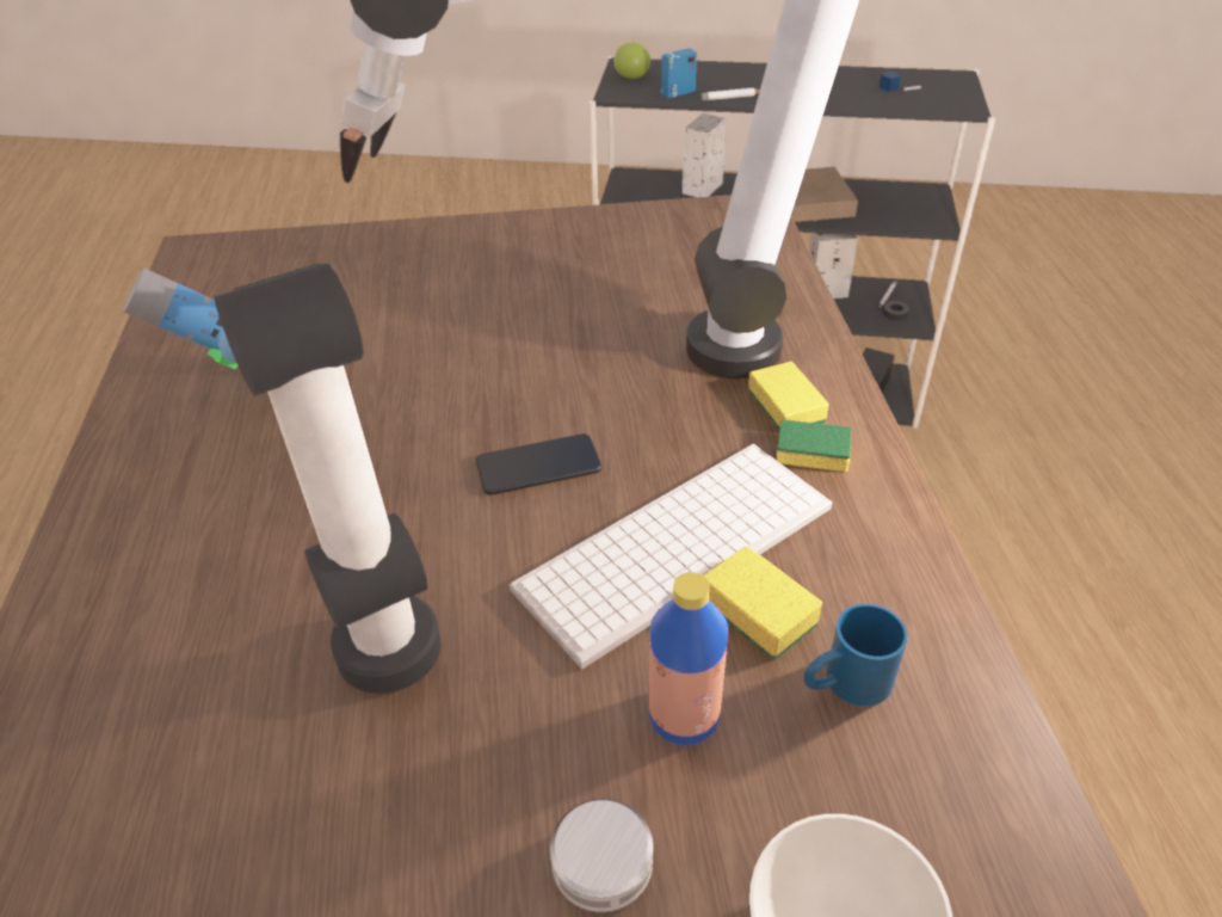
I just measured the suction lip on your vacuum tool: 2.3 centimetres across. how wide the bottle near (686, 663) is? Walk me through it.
Depth ≈ 84.5 cm
Opposite edges: (650, 656), (725, 660)
Apparent span = √((725 - 650)² + (660 - 656)²) = 75 px
Focal length ≈ 980 px
Actual span = depth · apparent span / focal length = 84.5 · 75 / 980 = 6.5 cm
